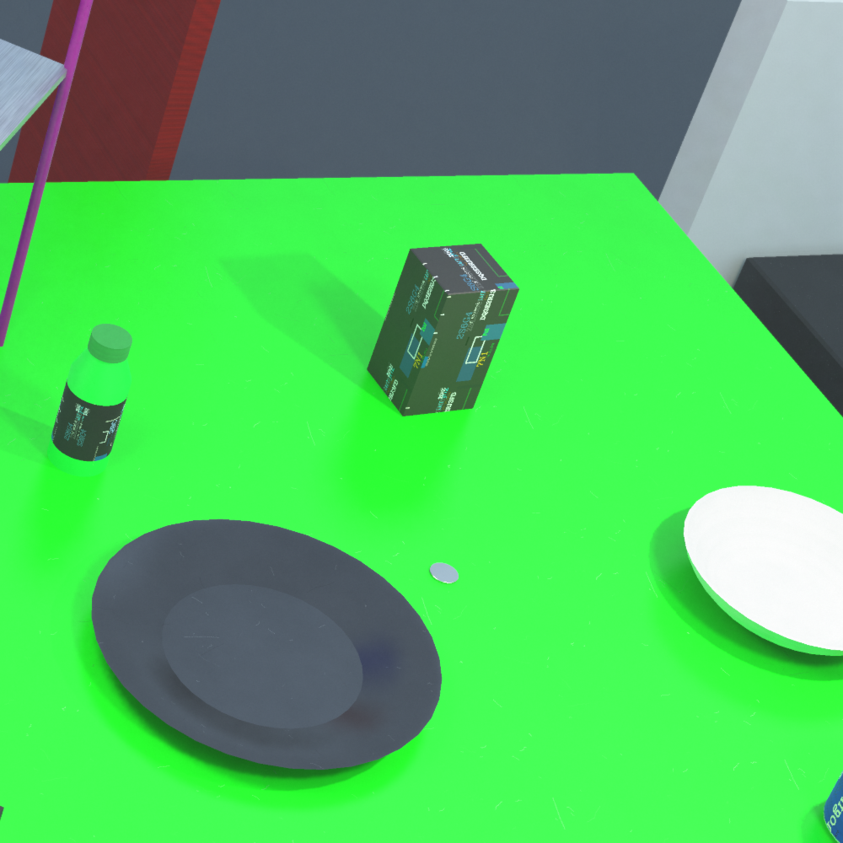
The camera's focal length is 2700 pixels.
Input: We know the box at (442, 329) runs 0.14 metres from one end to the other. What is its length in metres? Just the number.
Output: 0.14
